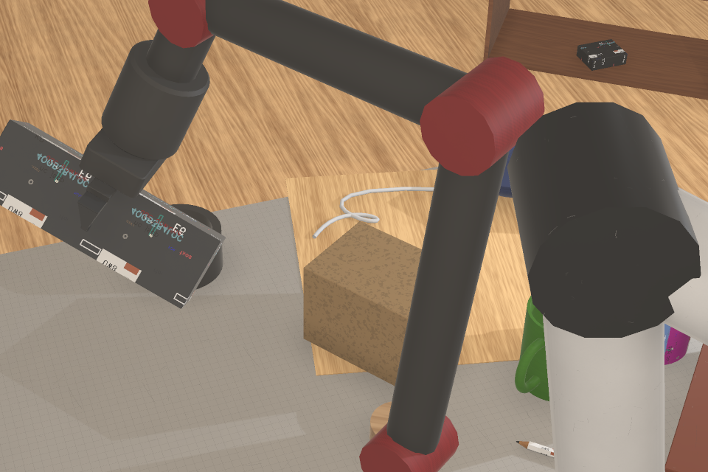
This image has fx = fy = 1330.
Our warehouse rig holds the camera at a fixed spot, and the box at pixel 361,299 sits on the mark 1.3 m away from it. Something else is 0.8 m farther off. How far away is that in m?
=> 2.1 m
